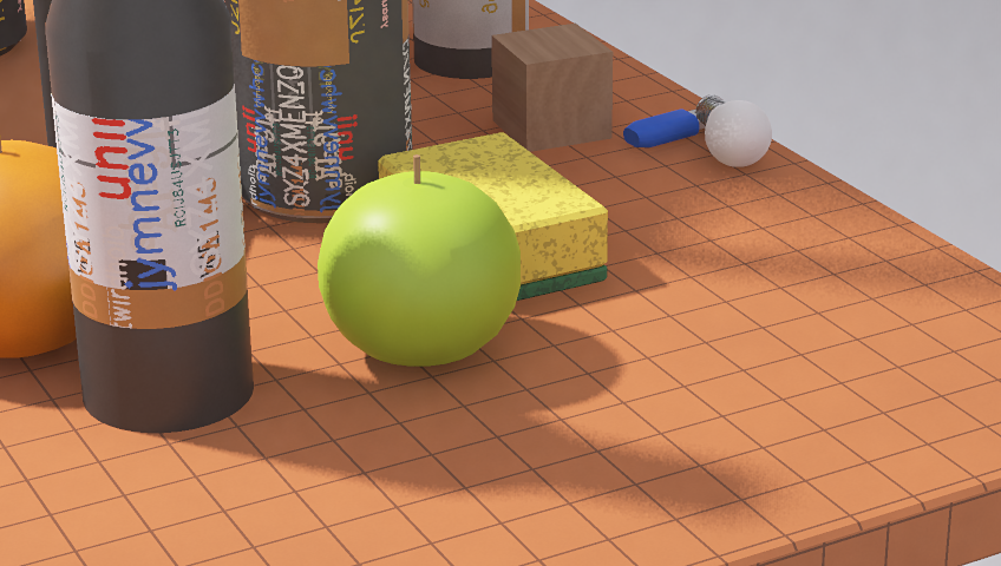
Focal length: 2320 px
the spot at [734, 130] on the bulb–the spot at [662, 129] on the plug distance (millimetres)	45
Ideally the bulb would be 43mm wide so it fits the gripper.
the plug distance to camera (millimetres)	1014
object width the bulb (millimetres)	28
